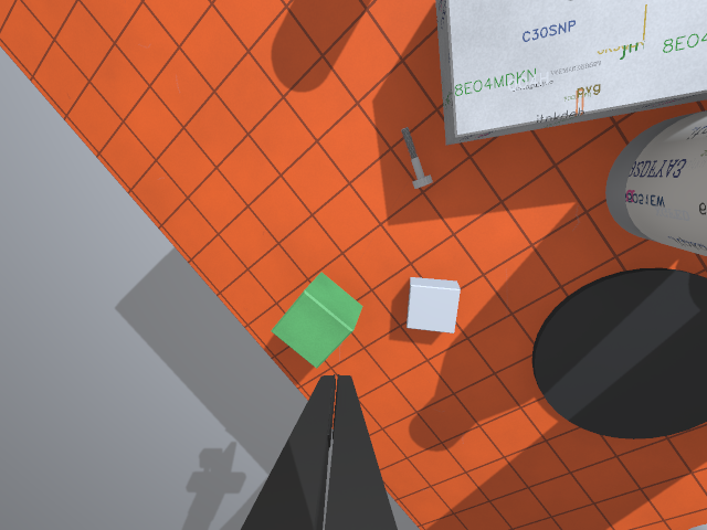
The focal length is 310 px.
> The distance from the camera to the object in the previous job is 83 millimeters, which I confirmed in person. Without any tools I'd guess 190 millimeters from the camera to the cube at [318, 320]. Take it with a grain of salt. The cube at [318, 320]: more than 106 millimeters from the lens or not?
Yes.
